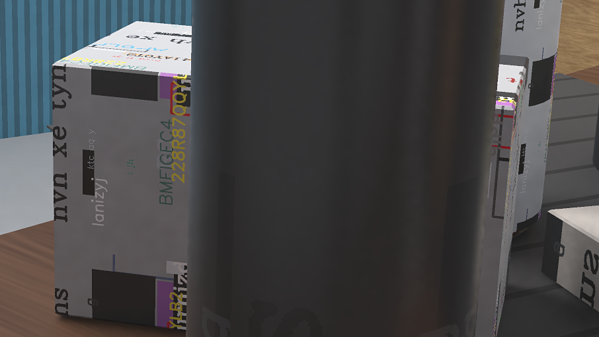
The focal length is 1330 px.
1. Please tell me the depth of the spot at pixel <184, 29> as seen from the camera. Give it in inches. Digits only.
16.9
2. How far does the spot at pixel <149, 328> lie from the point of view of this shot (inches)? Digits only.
15.4
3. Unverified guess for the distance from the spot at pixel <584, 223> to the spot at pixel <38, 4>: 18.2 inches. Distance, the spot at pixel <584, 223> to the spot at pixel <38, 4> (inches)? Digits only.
138.1
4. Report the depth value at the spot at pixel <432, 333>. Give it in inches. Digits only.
8.8
